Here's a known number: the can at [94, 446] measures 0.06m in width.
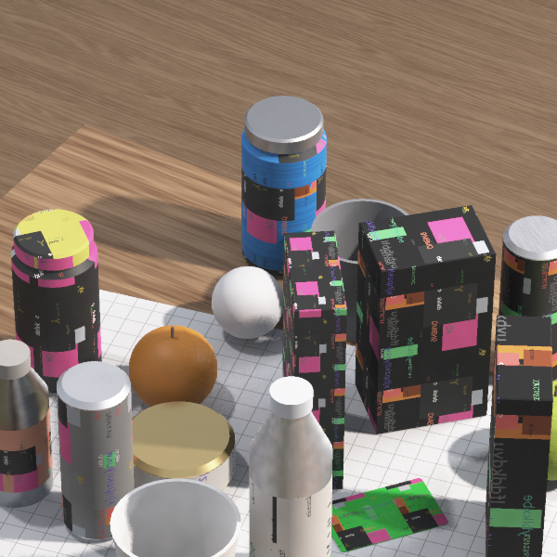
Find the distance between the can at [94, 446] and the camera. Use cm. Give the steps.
Real size ≈ 6.0 cm (your figure)
Edge pixels: (59, 451), (131, 449)
Size in pixels = √((131 − 59)² + (451 − 449)²) = 72 px
Focal length ≈ 3320 px
Depth = focal length × real size ÷ size in pixels = 3320 × 6.0 ÷ 72 = 276.7 cm
